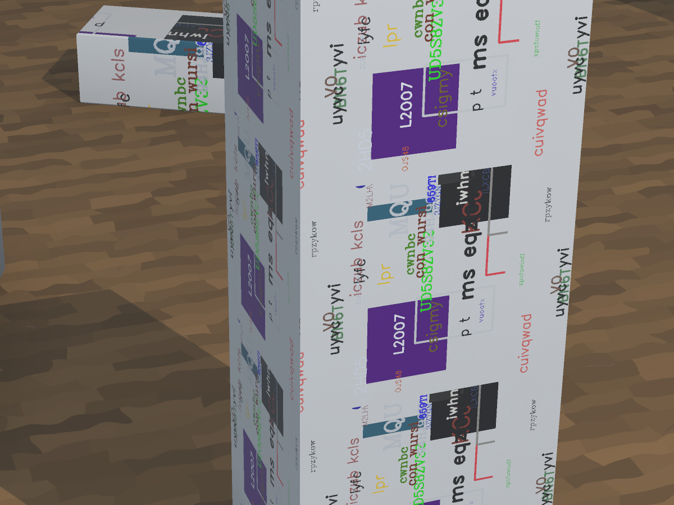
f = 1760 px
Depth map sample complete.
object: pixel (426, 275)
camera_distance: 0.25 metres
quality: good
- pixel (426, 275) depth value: 0.25 metres
